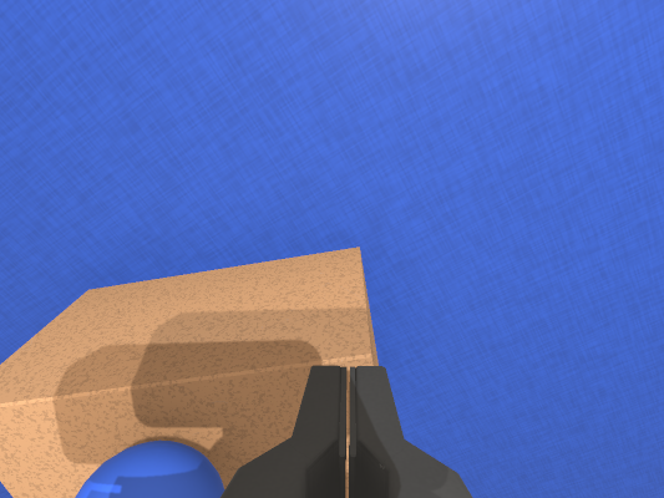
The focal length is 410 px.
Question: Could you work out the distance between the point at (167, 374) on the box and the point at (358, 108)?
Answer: 12 cm

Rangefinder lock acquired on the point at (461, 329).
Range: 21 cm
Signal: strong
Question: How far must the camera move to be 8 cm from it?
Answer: 13 cm

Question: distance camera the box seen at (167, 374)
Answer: 13 cm

